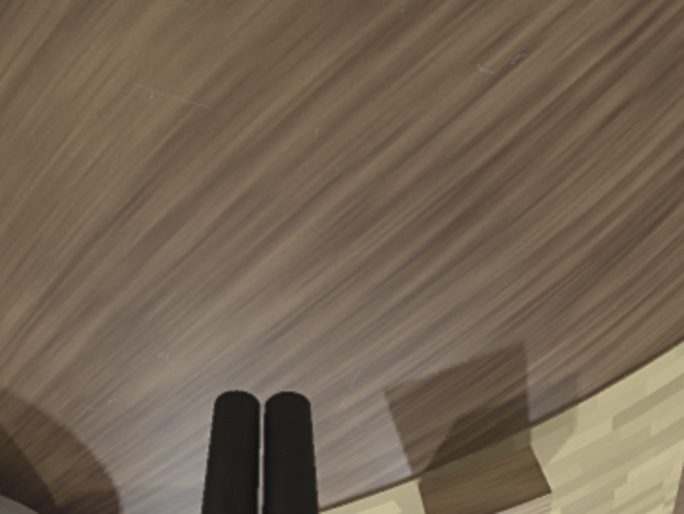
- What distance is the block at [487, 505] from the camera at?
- 207mm
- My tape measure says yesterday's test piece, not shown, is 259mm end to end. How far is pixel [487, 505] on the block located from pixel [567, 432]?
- 57mm
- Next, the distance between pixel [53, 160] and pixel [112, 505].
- 185mm
